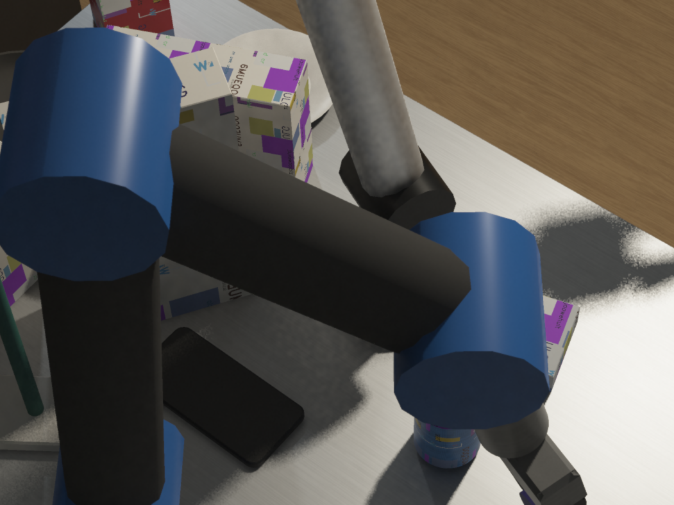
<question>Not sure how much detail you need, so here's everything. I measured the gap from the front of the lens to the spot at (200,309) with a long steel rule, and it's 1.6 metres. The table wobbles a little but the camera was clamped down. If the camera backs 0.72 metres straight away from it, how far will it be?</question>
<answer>2.32 metres</answer>
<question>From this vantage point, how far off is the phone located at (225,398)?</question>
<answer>1.53 metres</answer>
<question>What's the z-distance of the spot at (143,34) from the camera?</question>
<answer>1.59 metres</answer>
